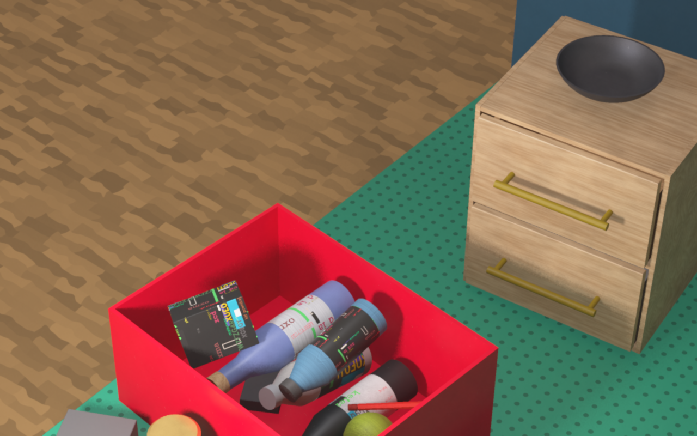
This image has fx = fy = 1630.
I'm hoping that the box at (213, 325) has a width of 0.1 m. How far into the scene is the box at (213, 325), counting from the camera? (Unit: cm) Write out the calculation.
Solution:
Physical size ≈ 9.2 cm
Endpoints: (179, 337), (247, 311)
Apparent size = √((247 - 179)² + (337 - 311)²) = 73 px
Depth = focal length × physical size / apparent size = 1630 × 9.2 / 73 = 205.4 cm
